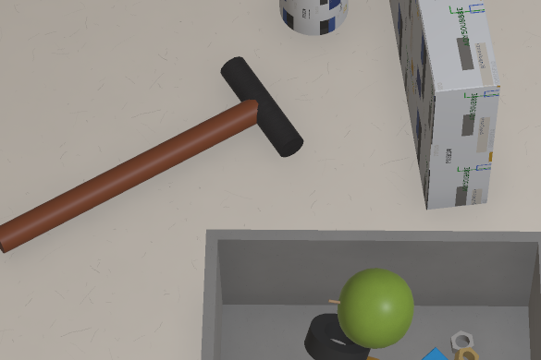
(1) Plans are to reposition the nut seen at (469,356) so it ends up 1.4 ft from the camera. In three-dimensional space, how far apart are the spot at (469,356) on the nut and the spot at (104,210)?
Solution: 1.2 ft
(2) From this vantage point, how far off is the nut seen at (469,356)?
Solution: 6.9 ft
